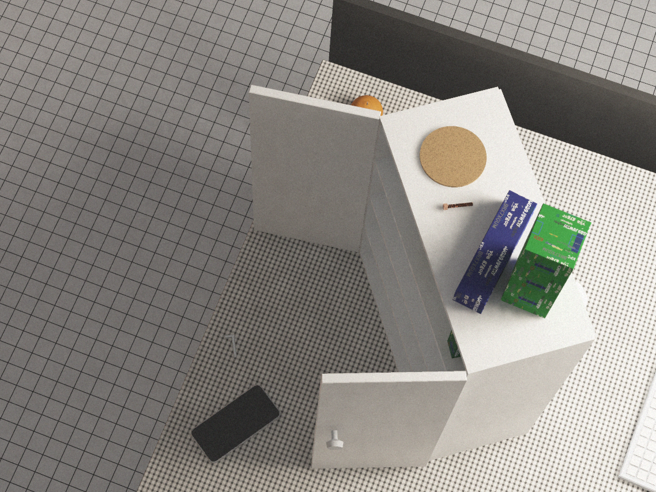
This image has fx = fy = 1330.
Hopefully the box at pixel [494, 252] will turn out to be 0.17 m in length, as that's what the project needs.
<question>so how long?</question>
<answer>Approximately 0.18 m.</answer>
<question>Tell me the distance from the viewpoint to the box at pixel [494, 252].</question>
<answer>Approximately 1.9 m.</answer>
